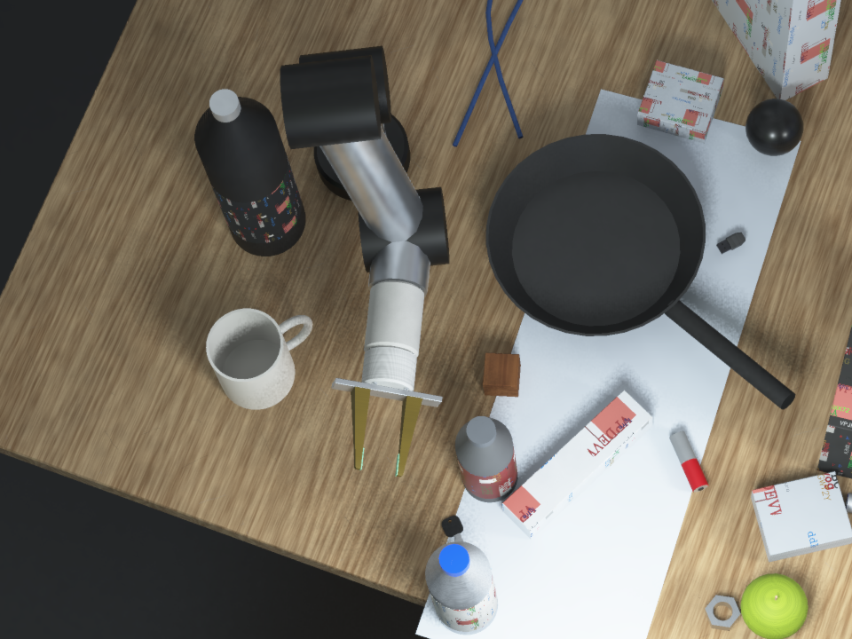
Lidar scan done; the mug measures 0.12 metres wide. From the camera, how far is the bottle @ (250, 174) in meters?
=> 3.15 metres.
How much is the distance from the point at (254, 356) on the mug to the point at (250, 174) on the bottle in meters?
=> 0.31 metres.
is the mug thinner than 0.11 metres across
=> No.
